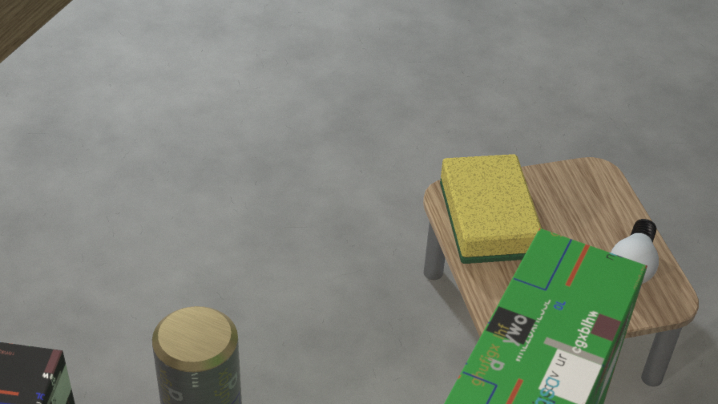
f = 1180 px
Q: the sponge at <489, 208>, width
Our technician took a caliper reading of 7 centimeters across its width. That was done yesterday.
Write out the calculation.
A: Physical size = 7.0 cm (from the question)
So the width is 7.0 cm.
